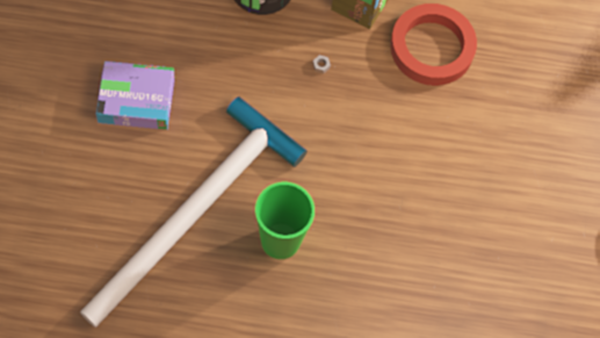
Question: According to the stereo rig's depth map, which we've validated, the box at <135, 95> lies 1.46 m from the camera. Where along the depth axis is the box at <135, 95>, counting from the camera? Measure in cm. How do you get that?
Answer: Depth ≈ 146.0 cm (your figure)
No estimate is needed, so the answer is 146.0 cm.
